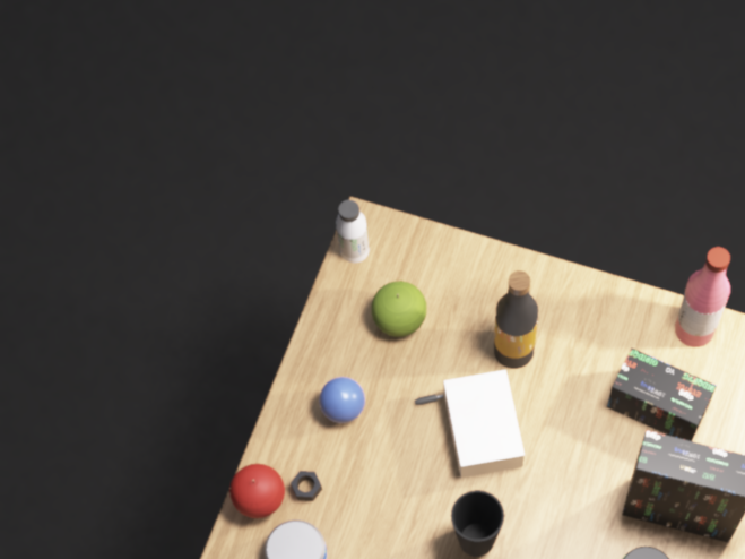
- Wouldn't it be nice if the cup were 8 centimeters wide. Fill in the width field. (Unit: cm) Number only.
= 7
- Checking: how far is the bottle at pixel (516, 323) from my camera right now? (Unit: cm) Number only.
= 216
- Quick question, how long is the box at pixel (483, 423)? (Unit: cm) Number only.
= 14
